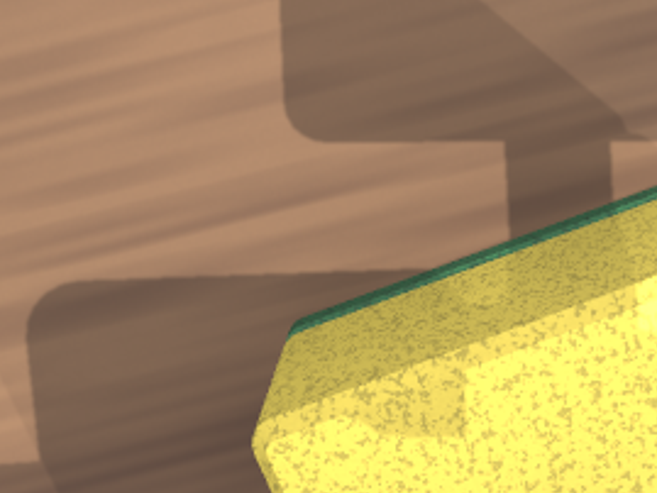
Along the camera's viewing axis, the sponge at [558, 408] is 12.1cm out.
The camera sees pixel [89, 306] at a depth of 16.4cm.
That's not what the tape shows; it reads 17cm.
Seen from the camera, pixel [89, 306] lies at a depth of 17cm.
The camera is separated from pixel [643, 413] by 12.4cm.
